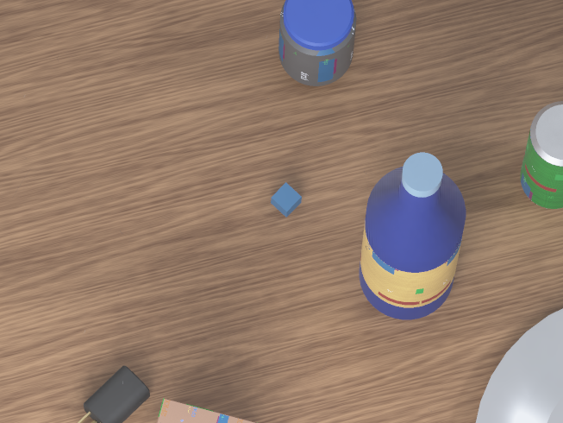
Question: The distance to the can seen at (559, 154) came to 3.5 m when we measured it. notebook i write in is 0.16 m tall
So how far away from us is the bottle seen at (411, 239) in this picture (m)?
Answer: Roughly 3.41 m

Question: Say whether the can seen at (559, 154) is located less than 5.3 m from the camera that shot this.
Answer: Yes

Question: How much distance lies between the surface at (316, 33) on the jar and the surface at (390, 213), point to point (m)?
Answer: Roughly 0.2 m

